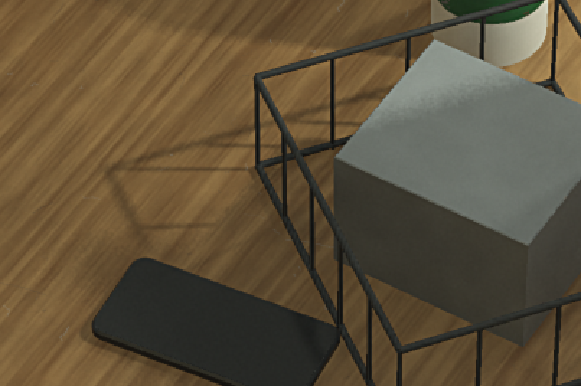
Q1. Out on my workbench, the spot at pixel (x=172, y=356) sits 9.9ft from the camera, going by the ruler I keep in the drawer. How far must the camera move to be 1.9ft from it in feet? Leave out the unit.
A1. 8

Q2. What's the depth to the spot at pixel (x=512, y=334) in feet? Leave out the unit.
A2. 9.9

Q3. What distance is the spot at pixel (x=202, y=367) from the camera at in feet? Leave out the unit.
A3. 9.9

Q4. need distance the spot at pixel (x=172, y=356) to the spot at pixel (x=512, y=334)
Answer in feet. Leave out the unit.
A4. 0.8

